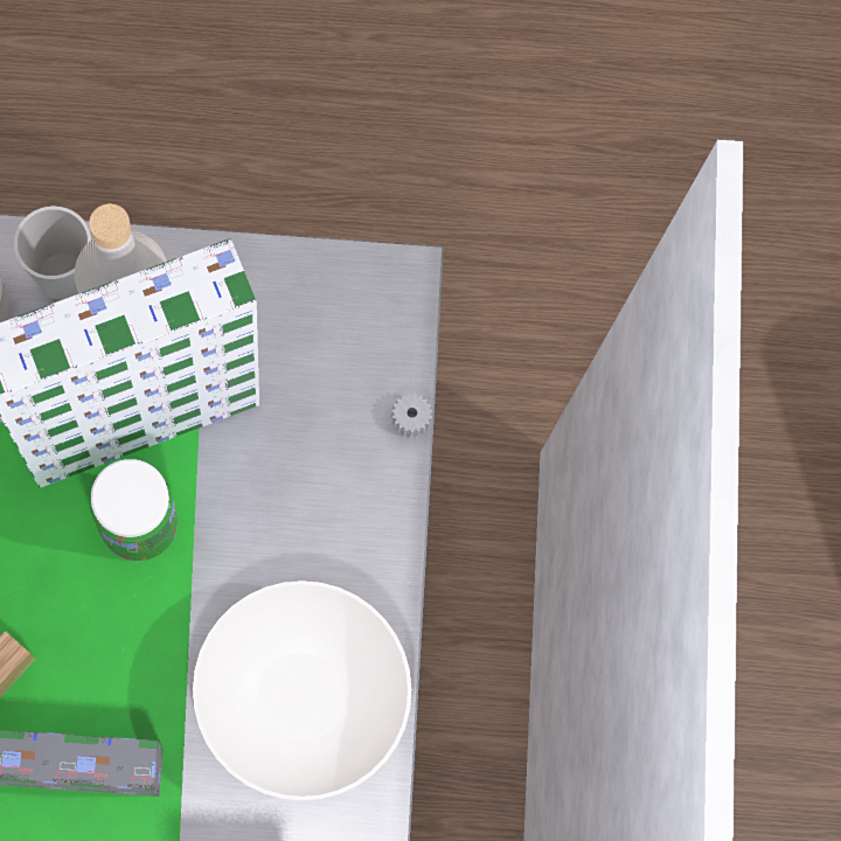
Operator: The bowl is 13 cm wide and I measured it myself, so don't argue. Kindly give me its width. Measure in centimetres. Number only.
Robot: 13
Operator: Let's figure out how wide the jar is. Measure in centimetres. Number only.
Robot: 5
